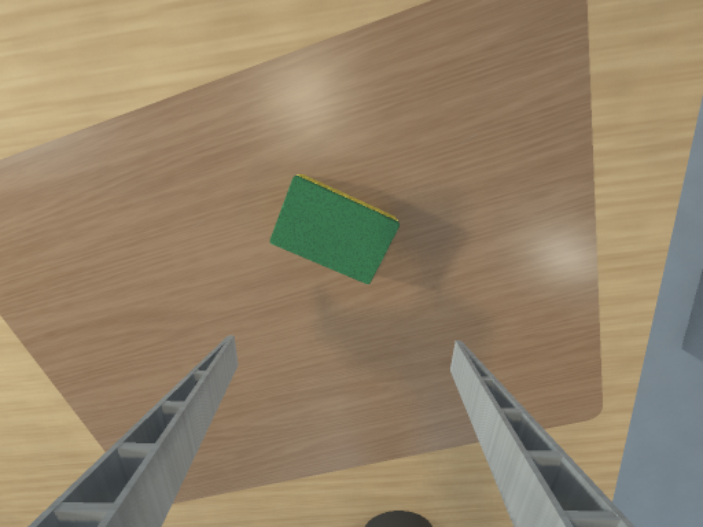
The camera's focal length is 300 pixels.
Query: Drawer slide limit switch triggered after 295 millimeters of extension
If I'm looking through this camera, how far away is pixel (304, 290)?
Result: About 272 millimeters.
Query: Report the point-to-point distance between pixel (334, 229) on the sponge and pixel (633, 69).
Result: About 238 millimeters.
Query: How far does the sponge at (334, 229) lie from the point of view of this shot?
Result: About 226 millimeters.
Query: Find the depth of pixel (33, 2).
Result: About 204 millimeters.
